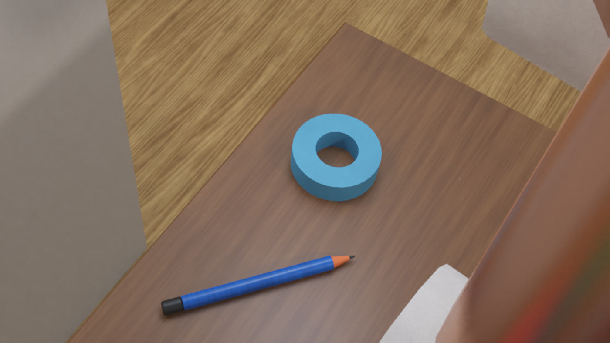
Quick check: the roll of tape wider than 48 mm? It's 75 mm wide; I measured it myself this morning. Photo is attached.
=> Yes
